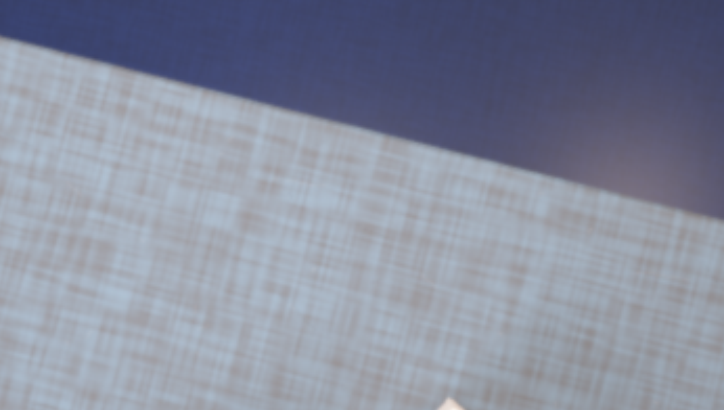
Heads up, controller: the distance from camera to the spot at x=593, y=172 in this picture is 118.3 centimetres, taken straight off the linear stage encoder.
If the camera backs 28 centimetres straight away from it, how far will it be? 146.3 centimetres
